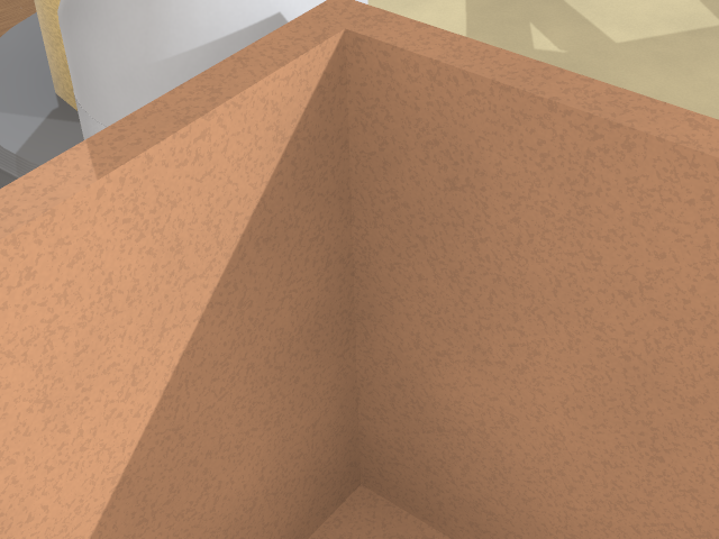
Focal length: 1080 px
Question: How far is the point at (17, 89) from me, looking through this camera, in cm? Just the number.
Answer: 33.4

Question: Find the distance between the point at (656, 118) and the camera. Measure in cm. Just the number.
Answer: 15.5

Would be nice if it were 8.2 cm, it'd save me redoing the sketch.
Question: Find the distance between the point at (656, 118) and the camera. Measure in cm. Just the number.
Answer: 15.5

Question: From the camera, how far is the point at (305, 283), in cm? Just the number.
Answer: 19.9

